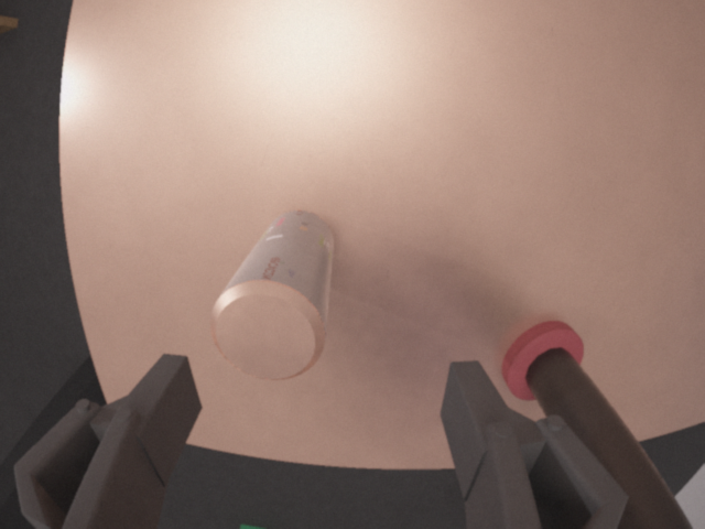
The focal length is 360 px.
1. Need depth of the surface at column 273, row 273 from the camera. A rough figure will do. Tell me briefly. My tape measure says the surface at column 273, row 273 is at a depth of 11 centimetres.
It's 11 centimetres away.
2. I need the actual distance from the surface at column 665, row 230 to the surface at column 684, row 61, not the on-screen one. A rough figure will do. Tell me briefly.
It comes to 13 centimetres.
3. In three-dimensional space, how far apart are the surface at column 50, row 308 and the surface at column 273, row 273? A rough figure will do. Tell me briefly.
It comes to 127 centimetres.
